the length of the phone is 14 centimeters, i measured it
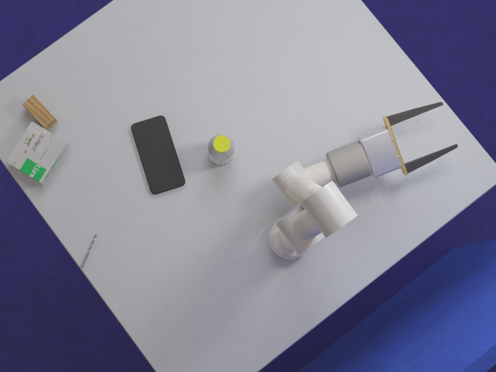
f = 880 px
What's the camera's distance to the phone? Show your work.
Physical span ~ 14.0 cm (your figure)
Opposite edges: (146, 119), (169, 189)
Span in the image = sqrt((169 - 146)**2 + (189 - 119)**2) = 74 px
Depth = focal length * physical span / span in the image = 880 * 14.0 / 74 = 166.5 cm
